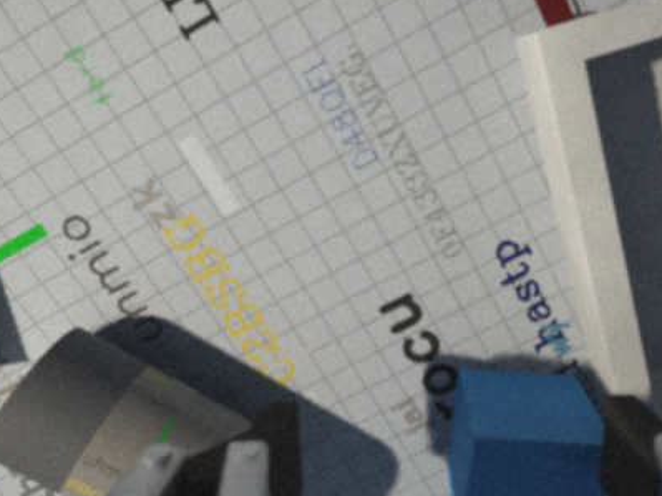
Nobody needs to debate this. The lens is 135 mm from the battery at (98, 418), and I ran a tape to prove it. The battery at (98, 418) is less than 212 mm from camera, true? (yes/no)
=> yes
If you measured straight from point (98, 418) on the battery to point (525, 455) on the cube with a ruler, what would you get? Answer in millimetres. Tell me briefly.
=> Straight line: 93 mm.
